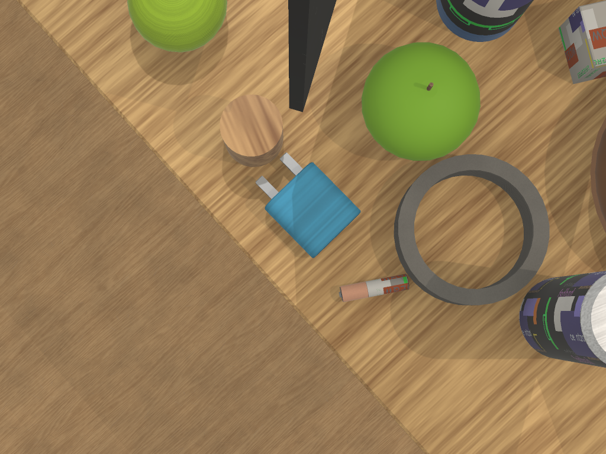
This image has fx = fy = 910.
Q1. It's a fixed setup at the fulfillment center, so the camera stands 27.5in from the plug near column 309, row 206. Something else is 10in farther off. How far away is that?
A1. 37.5in

